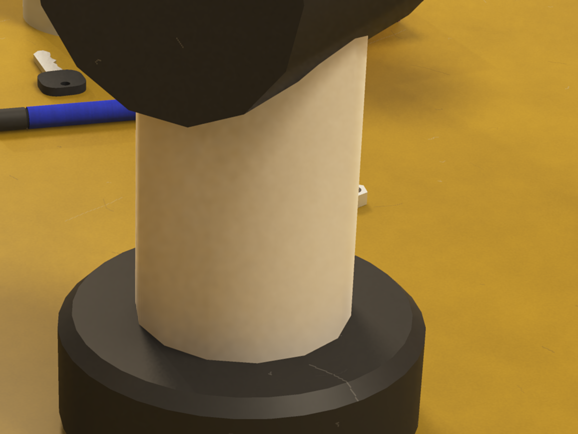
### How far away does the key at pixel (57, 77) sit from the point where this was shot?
76 cm

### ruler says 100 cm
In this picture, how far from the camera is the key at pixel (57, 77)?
100 cm

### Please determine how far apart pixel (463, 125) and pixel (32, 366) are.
31.8 cm

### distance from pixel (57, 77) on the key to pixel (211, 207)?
38.1 cm

